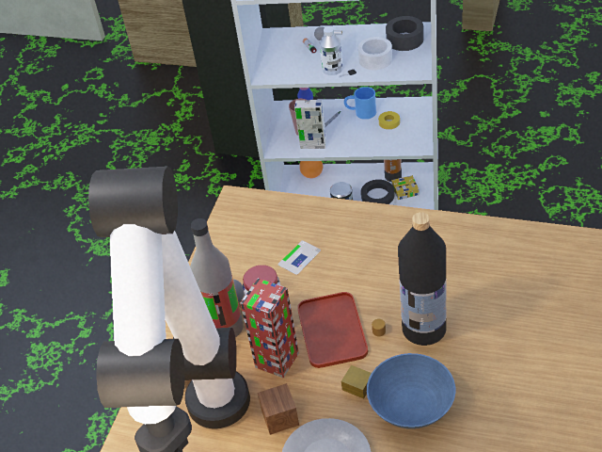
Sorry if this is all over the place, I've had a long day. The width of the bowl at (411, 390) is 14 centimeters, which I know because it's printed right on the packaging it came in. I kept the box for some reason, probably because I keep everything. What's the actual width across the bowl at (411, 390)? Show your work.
Real size ~ 14.0 cm (as stated)
Answer: 14.0 cm
